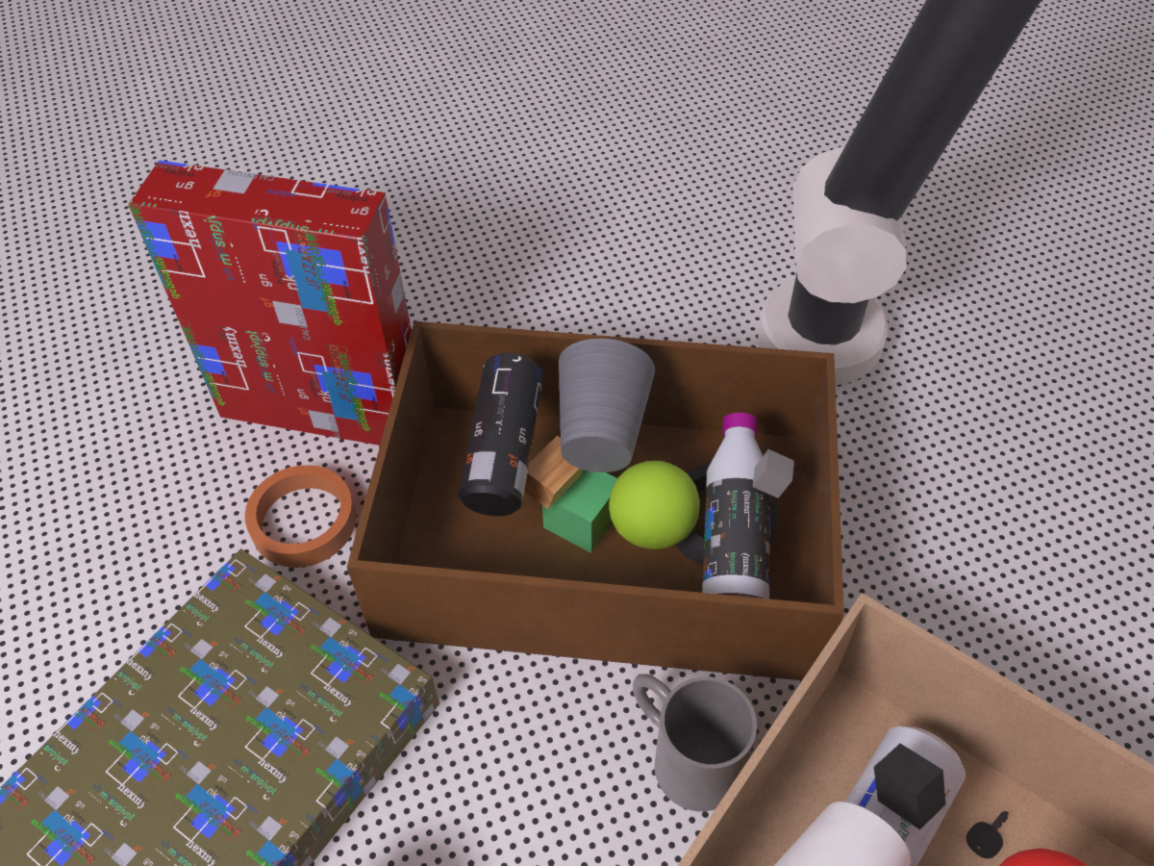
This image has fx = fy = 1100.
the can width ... 5.2 cm.
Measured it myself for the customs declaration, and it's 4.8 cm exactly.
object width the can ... 4.8 cm.
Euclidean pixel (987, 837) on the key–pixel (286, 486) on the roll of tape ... 61.6 cm.
